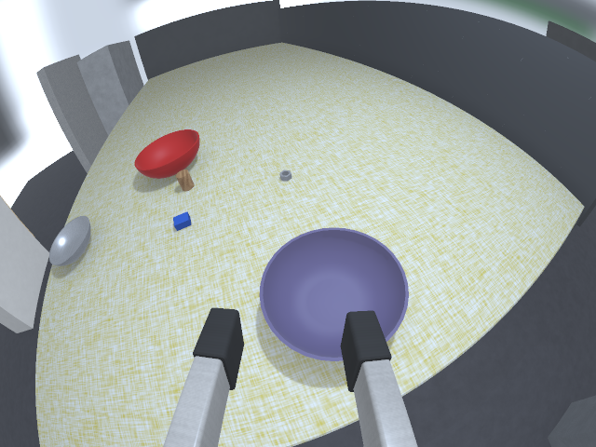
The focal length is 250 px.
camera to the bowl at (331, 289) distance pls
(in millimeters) 242 mm
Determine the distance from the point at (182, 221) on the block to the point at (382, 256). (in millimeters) 256 mm
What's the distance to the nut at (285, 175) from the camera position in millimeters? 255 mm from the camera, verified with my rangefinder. 255 mm
